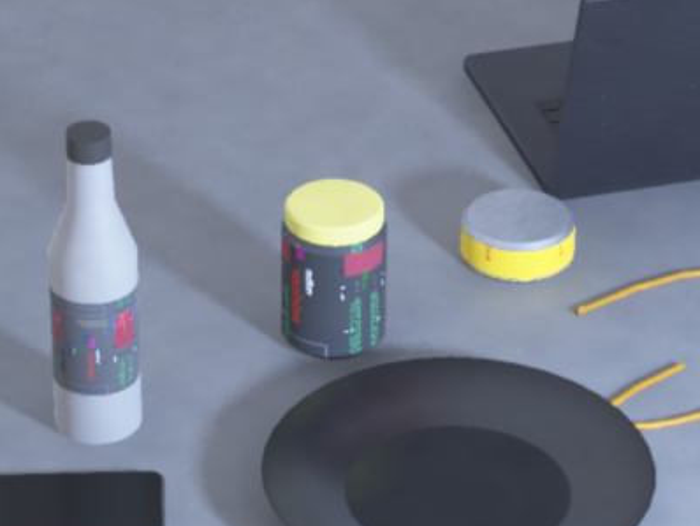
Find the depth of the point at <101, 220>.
~2.26 m.
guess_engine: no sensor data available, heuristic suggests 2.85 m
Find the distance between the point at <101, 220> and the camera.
~2.26 m.
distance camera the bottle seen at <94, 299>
~2.28 m.
